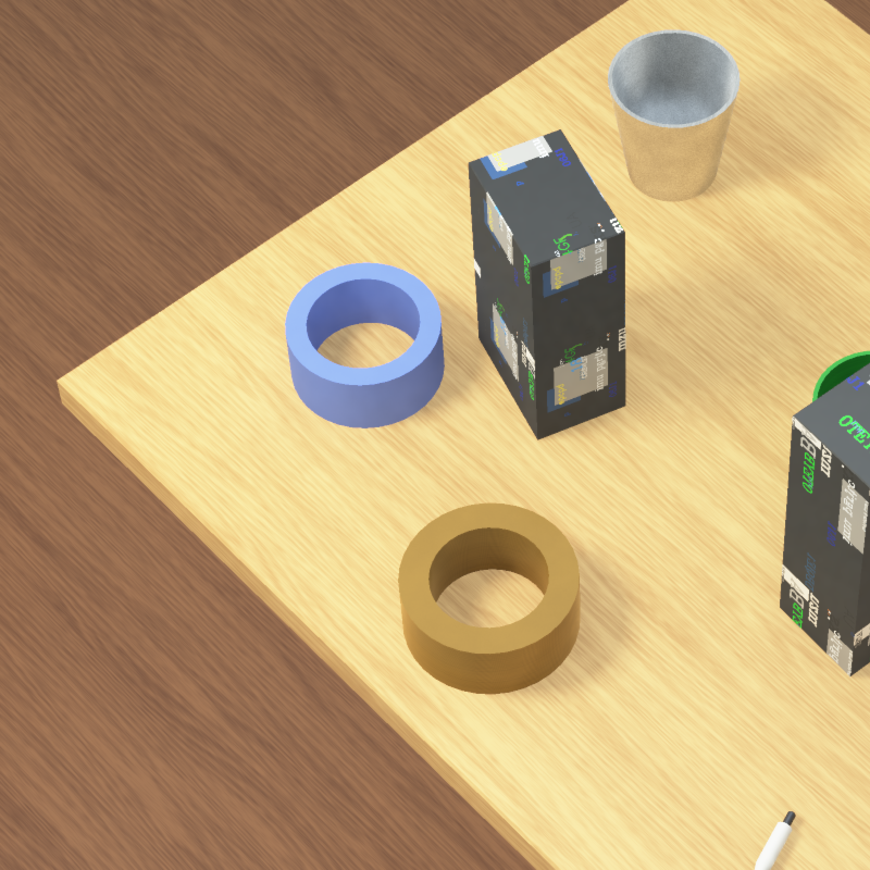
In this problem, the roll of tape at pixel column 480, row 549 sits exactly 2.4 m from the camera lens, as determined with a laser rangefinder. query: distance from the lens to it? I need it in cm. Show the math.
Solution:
Distance ≈ 240.0 cm, as given
No estimate is needed, so the answer is 240.0 cm.
